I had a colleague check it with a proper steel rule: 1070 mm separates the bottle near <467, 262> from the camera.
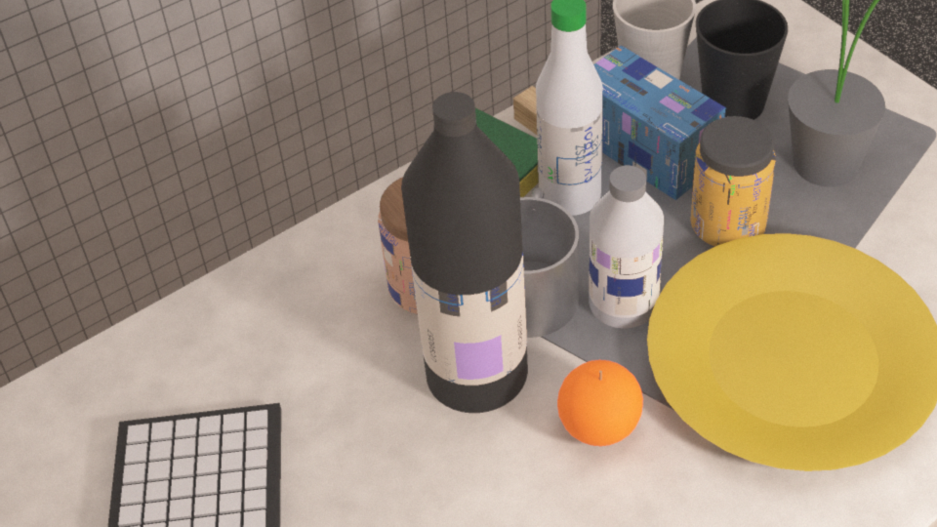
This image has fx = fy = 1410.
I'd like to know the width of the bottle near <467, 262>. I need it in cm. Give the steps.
Depth ≈ 107.0 cm (given)
Edge pixels: (410, 257), (521, 247)
Size in pixels = √((521 - 410)² + (257 - 247)²) = 111 px
Real size = depth · size in pixels / focal length = 107.0 · 111 / 1410 = 8.4 cm
